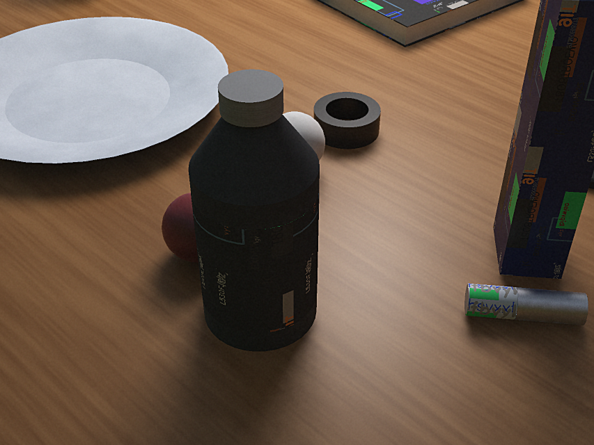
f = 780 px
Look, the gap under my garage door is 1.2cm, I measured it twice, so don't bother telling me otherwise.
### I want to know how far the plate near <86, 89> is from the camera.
about 63.5cm

